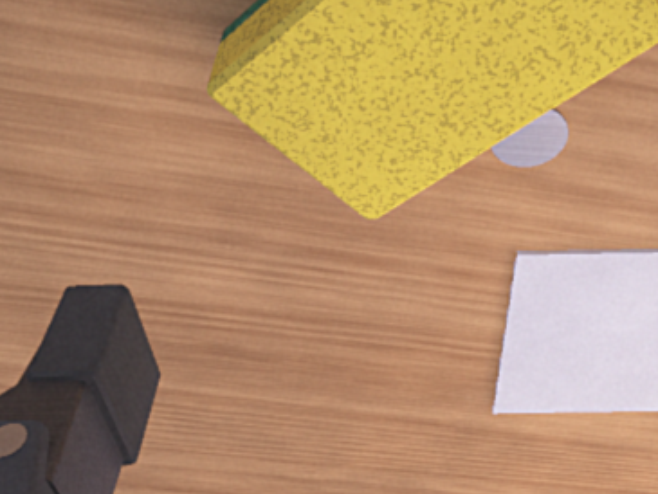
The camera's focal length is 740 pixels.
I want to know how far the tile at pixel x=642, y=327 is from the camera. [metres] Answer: roughly 0.29 m
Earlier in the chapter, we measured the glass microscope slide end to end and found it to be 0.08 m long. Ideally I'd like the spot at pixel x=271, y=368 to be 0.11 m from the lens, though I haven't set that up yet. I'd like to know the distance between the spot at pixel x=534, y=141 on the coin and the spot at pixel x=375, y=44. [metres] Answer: roughly 0.07 m
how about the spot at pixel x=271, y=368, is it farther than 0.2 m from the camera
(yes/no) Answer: yes
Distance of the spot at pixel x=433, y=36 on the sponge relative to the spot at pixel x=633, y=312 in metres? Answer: roughly 0.17 m
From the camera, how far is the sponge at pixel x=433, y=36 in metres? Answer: roughly 0.17 m
